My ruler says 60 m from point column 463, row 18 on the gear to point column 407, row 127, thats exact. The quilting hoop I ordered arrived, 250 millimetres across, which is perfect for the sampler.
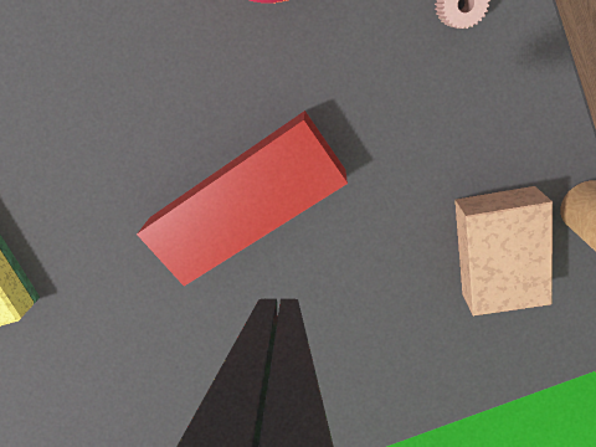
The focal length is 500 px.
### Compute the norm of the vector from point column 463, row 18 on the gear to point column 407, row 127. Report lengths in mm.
It looks closer to 60 millimetres, so I'd double-check that 60 m.

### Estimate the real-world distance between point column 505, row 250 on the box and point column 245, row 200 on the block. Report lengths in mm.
That's roughly 143 millimetres.

